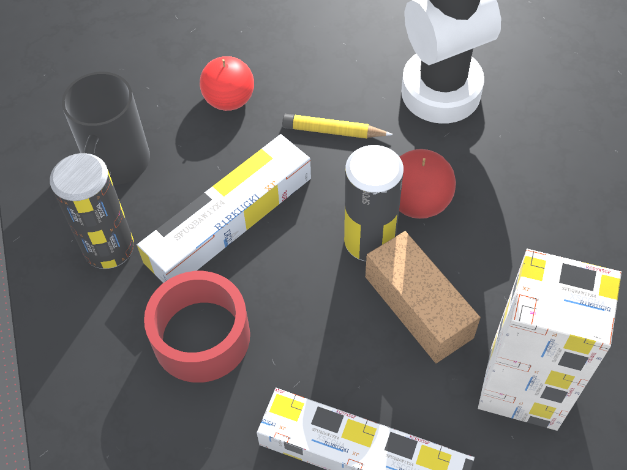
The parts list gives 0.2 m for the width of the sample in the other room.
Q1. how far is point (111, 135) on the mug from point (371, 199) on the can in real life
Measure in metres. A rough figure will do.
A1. about 0.28 m

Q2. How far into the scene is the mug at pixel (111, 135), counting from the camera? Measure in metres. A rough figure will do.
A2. about 0.9 m

